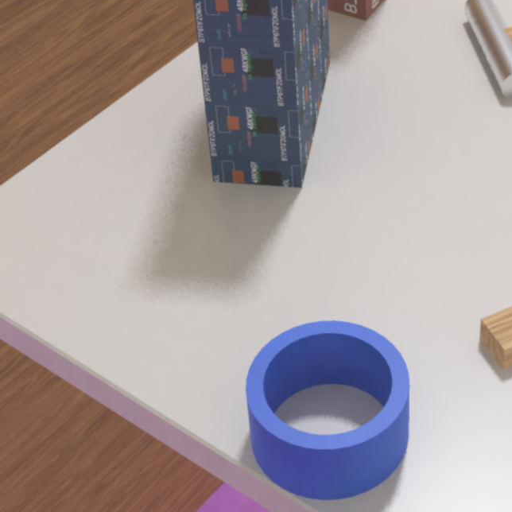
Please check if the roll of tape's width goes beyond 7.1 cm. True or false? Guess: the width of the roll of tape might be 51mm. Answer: True
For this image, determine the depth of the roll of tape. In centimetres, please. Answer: 86.9
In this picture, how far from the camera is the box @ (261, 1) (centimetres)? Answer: 91.7
